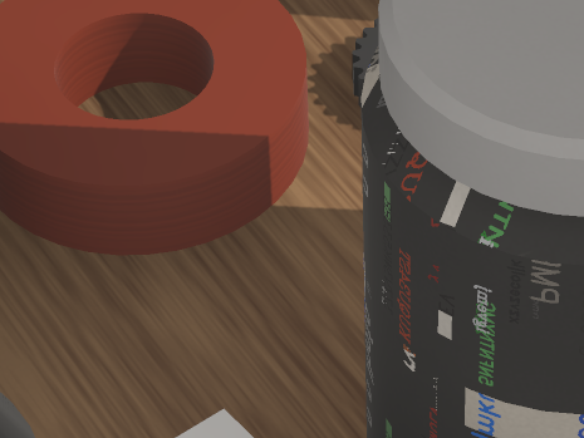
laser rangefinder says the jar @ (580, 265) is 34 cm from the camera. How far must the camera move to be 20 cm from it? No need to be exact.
14 cm

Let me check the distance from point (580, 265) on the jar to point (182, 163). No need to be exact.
14 cm

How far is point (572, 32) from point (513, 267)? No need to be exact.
3 cm

